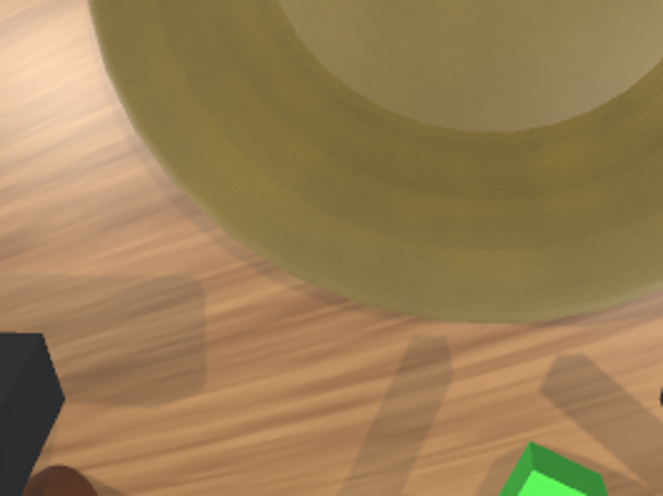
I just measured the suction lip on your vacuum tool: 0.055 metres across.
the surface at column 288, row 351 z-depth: 0.22 metres
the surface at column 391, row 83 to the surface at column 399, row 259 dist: 0.05 metres
